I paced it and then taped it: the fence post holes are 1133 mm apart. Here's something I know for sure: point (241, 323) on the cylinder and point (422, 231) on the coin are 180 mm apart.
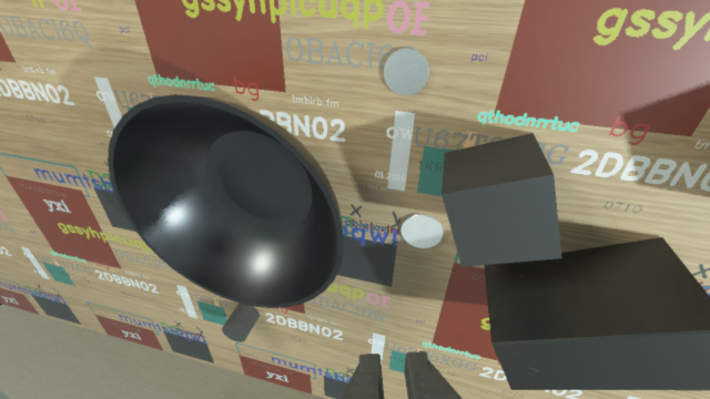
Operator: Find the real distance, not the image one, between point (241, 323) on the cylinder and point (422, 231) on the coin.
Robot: I get 180 mm.
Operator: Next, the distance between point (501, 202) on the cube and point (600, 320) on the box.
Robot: 73 mm
